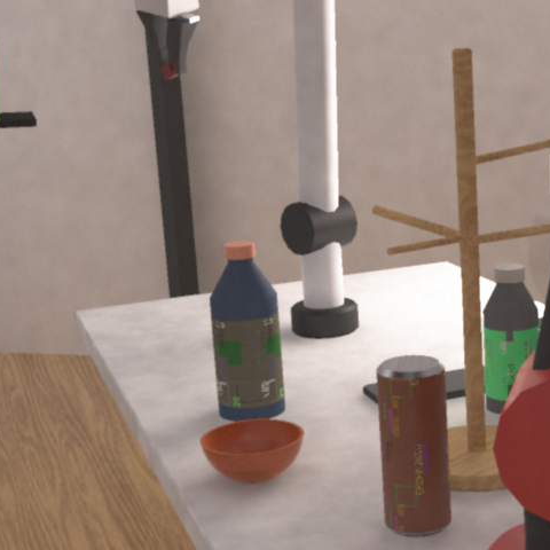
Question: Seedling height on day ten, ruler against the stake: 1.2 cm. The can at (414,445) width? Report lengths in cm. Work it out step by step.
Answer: Depth: about 95.4 cm
Edge pixels: (380, 447), (447, 444)
Apparent size = sqrt((447 - 380)^2 + (447 - 444)^2) = 67 px
Focal length: about 1240 px
Real size = depth * apparent size / focal length = 95.4 * 67 / 1240 = 5.2 cm
